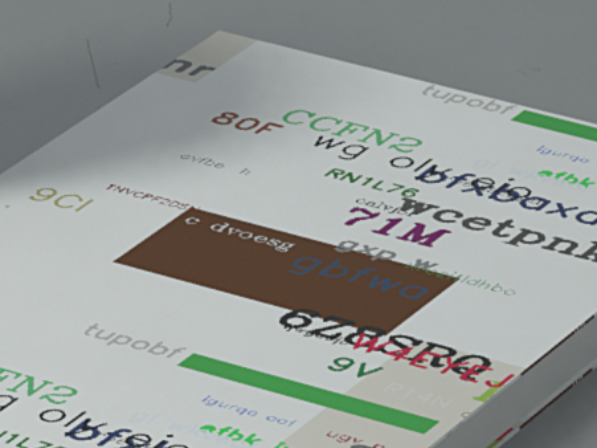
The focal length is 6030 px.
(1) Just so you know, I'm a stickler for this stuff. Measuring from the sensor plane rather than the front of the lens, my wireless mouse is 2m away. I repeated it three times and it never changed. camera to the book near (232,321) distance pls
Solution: approx. 1.39m
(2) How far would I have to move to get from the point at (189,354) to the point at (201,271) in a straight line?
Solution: approx. 0.04m
